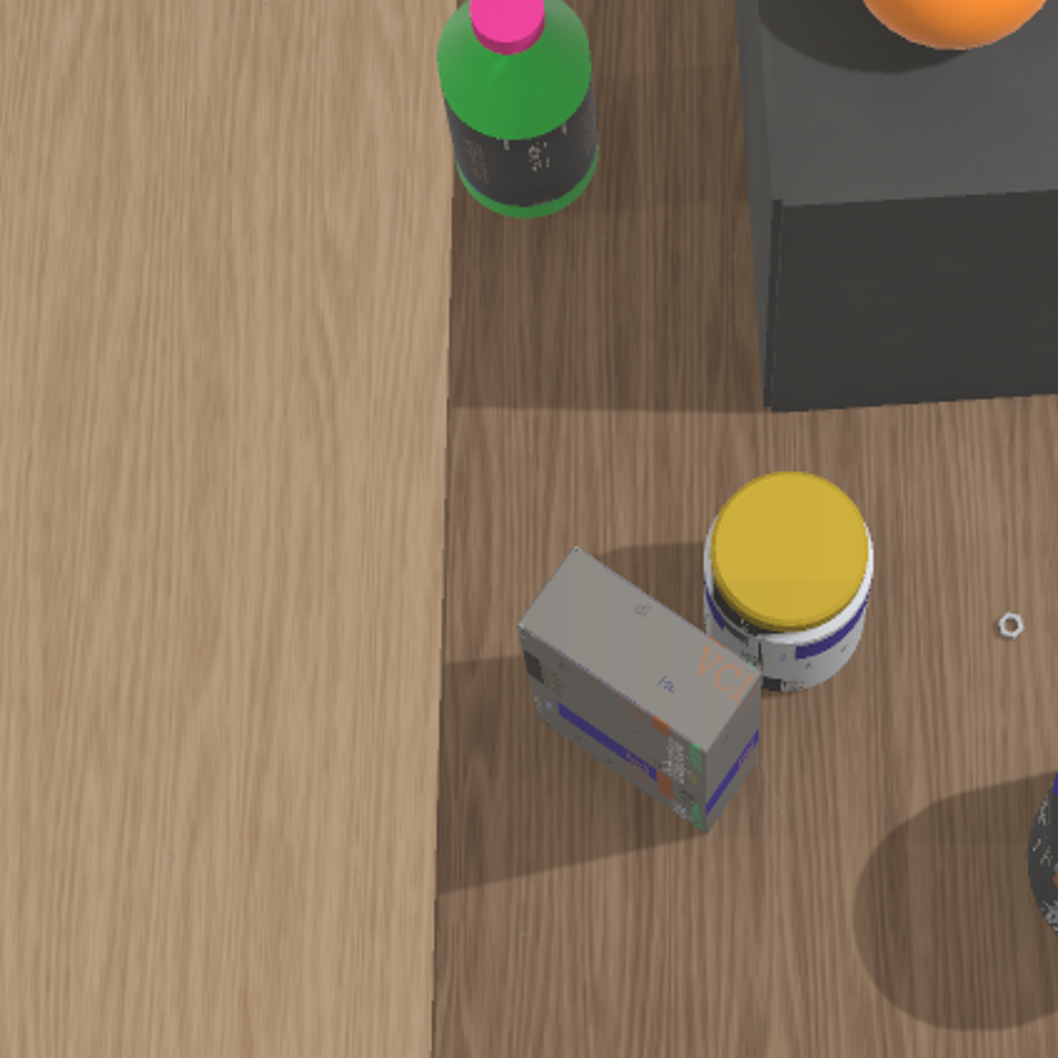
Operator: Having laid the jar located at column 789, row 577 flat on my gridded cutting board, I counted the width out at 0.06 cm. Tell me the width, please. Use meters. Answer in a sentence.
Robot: I think there's been a mix-up: it looks like 0.06 m, not 0.06 cm.
